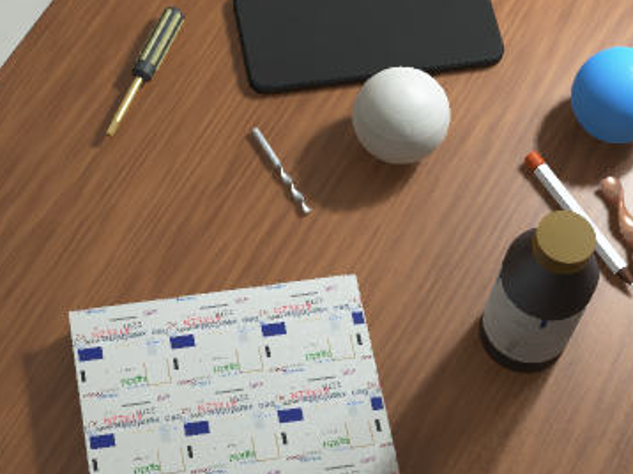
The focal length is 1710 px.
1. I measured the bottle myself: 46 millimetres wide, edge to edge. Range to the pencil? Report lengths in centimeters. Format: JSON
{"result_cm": 99.8}
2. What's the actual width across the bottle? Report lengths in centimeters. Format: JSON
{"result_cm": 4.6}
